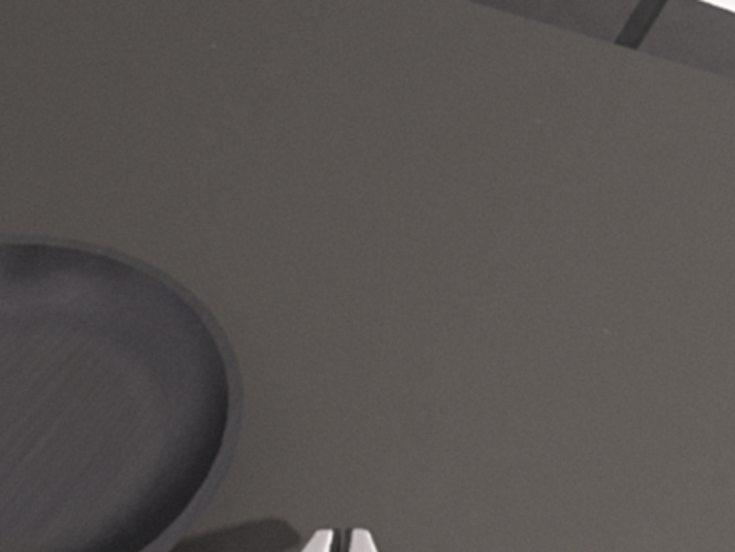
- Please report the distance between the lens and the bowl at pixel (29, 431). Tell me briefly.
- Somewhere near 12.5 cm.
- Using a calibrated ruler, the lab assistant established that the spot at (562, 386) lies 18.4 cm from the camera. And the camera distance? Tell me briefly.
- From what you told me, 18.4 cm.
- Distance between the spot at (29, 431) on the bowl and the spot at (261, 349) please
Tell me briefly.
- 5.4 cm
